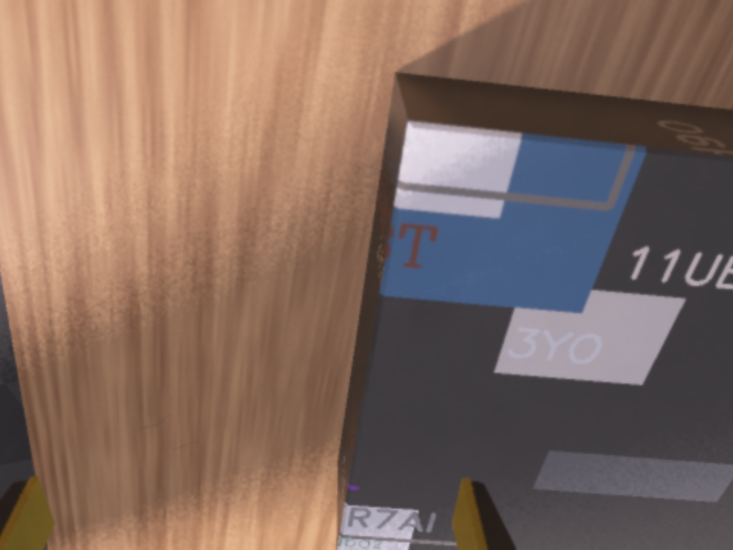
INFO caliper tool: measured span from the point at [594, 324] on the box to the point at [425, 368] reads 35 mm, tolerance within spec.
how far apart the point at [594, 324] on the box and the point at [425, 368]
35 mm
